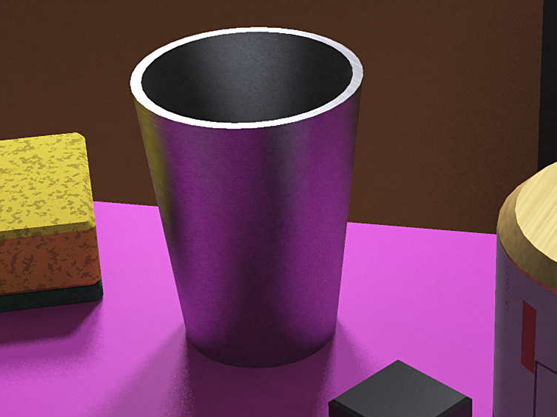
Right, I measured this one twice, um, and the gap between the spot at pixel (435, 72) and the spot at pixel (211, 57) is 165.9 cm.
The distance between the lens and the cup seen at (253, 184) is 50 cm.
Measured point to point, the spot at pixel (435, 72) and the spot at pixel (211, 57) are 165.9 cm apart.
